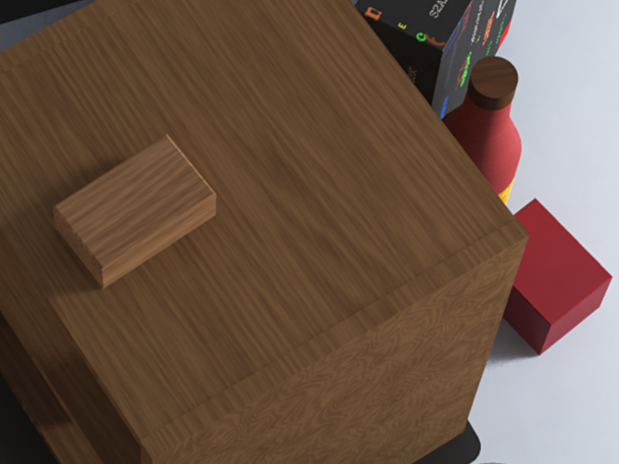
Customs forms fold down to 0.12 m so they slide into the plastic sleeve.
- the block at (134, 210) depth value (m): 1.2
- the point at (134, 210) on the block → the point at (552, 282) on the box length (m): 0.4
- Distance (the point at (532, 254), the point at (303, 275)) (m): 0.3
